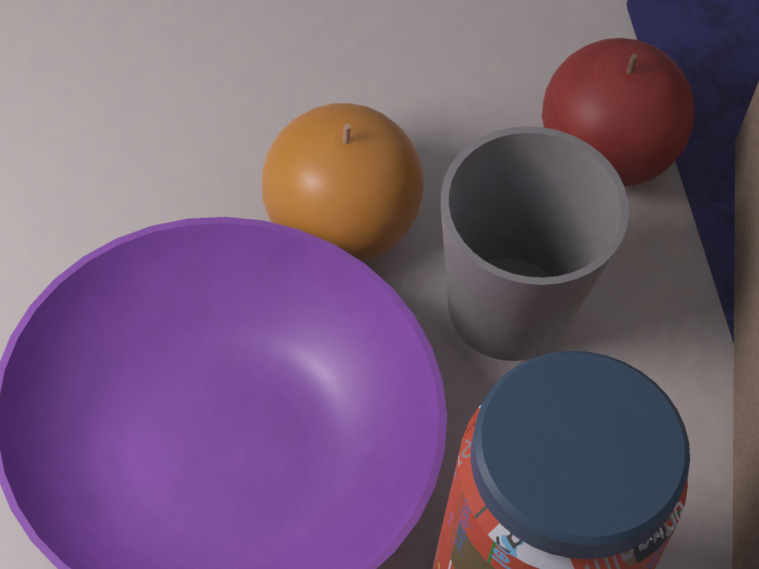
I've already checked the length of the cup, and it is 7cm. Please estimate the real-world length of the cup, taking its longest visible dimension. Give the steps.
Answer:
Physical size ≈ 7.0 cm (from the question)
No estimate is needed, so the answer is 7.0 cm.
